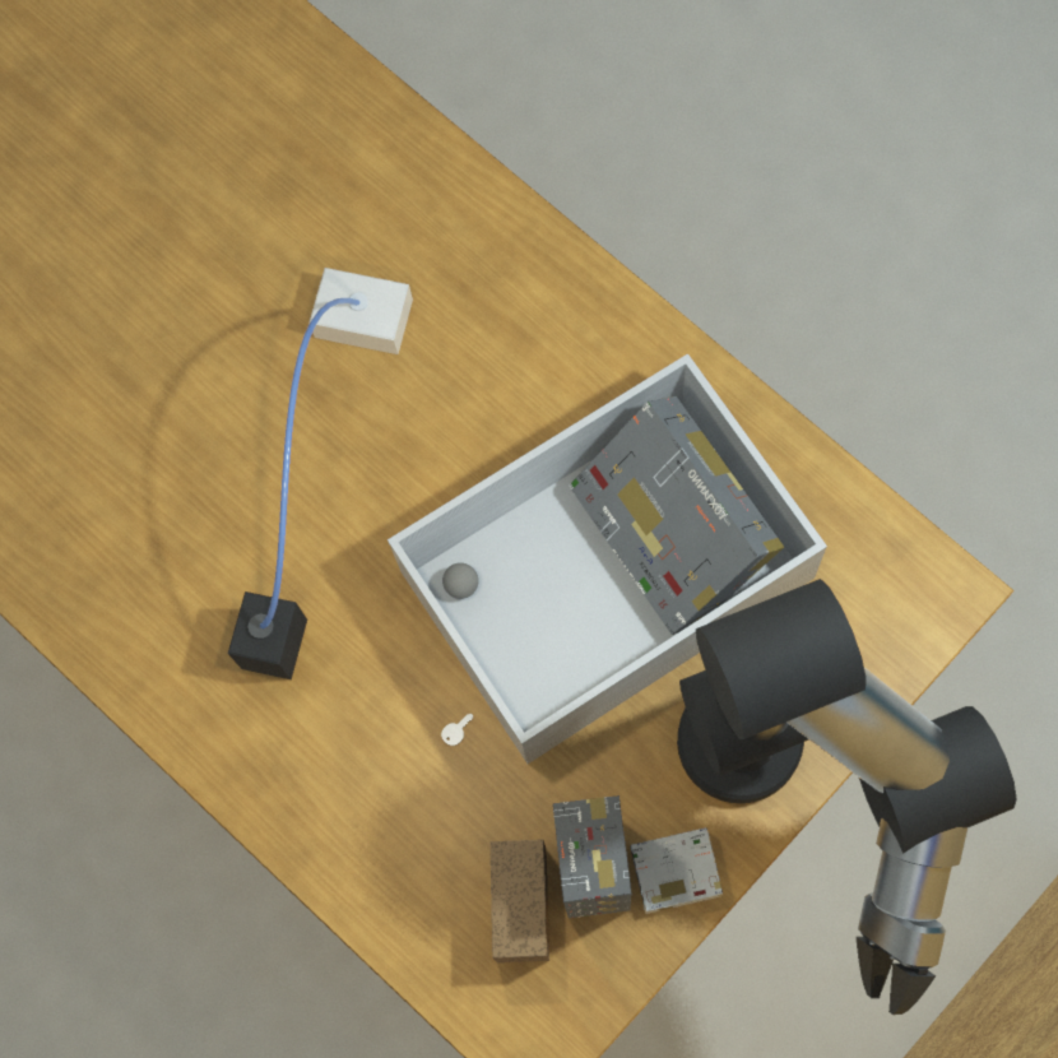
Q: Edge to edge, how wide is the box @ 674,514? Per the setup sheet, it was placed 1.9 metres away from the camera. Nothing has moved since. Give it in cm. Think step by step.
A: Distance ≈ 190.0 cm (given)
Edges: (614, 553), (729, 470)
Span in the image = √((729 − 614)² + (553 − 470)²) = 142 px
Focal length ≈ 1770 px
Real span = distance × span in the image / focal length = 190.0 × 142 / 1770 = 15.2 cm
